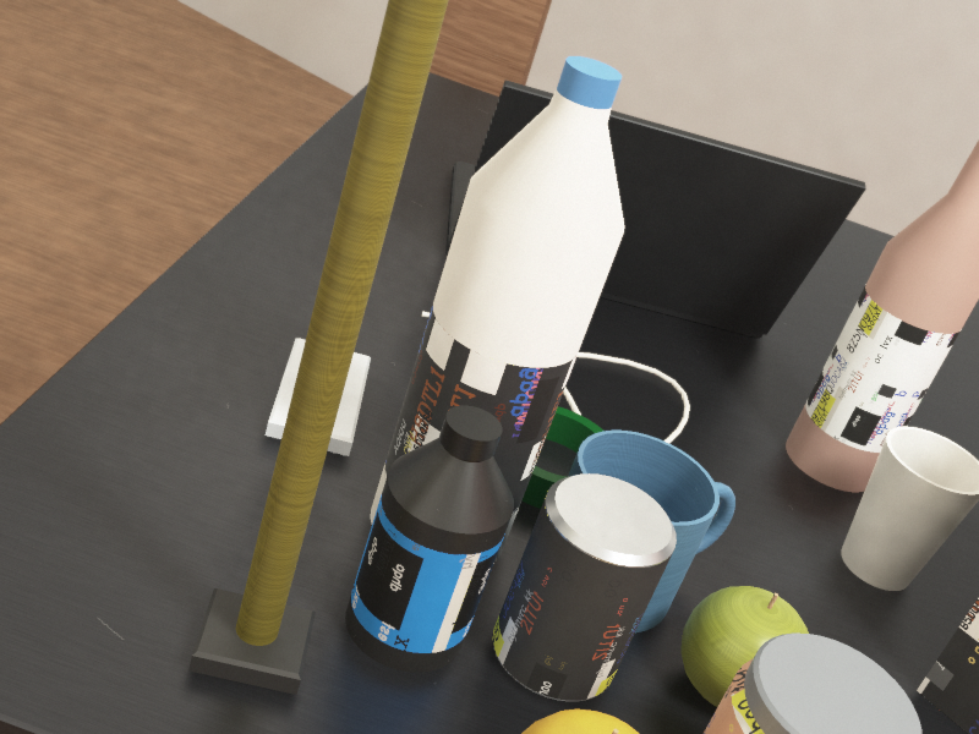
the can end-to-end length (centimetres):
12.6
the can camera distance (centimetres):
63.5
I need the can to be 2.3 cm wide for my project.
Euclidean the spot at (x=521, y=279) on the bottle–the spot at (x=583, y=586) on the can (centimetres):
16.3
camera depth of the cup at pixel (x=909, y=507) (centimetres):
81.9
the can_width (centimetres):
7.1
